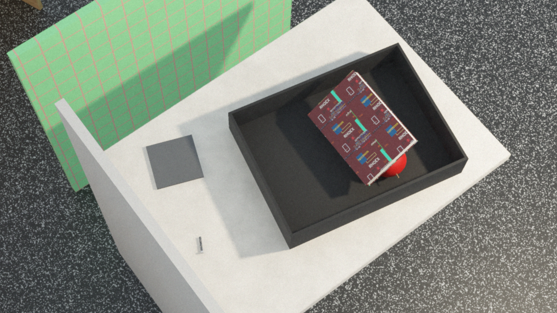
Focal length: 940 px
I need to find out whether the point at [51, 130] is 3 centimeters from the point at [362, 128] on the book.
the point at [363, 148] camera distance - 190 centimeters
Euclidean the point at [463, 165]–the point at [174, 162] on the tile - 60 centimeters
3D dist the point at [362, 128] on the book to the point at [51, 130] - 80 centimeters
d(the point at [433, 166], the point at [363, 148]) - 18 centimeters
